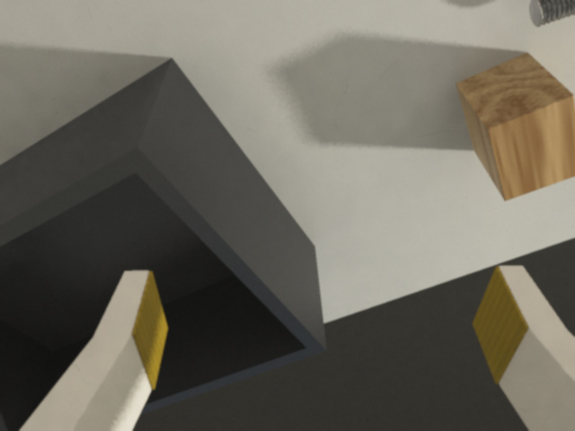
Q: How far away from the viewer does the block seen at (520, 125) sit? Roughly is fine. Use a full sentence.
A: The z-distance from the camera to the block seen at (520, 125) is 20 cm.
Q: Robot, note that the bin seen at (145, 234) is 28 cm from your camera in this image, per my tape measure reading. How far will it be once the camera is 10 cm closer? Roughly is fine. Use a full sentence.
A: That would be 18 cm.
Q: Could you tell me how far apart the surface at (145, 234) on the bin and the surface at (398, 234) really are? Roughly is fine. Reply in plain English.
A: Straight-line distance, the surface at (145, 234) on the bin to the surface at (398, 234): 15 cm.
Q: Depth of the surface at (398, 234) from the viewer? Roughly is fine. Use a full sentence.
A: The distance from the camera to the surface at (398, 234) is 29 cm.
